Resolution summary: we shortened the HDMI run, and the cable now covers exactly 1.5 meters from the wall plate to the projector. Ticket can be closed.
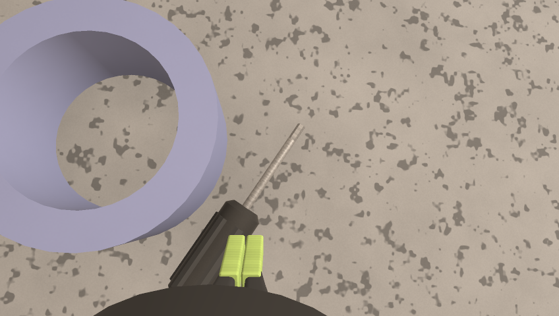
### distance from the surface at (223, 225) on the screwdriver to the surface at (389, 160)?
Approx. 0.101 meters.

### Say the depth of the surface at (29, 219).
Approx. 0.13 meters.

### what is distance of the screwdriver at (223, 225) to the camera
Approx. 0.161 meters.

